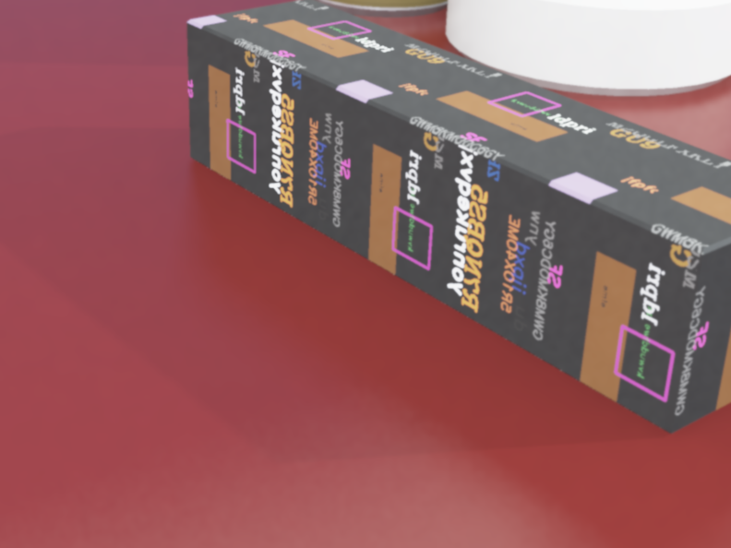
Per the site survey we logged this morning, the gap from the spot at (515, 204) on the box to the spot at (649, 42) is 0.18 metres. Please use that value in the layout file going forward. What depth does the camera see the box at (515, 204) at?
0.284 metres
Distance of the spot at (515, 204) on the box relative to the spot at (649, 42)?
0.18 metres
